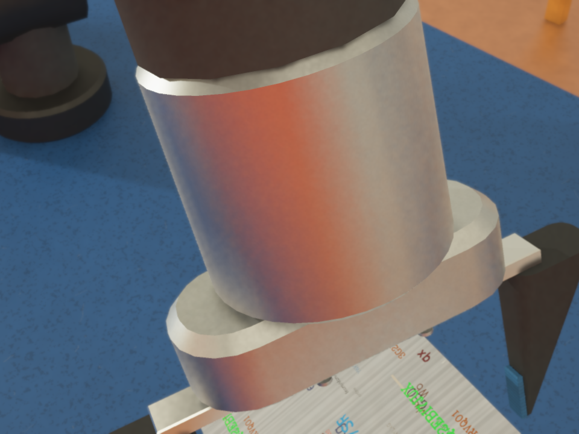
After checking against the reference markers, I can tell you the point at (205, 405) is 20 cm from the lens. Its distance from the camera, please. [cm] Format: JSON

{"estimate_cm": 20}

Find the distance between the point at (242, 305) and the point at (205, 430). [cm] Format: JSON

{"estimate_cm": 12.2}

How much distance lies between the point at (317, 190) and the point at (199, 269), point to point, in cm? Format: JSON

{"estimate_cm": 36.8}

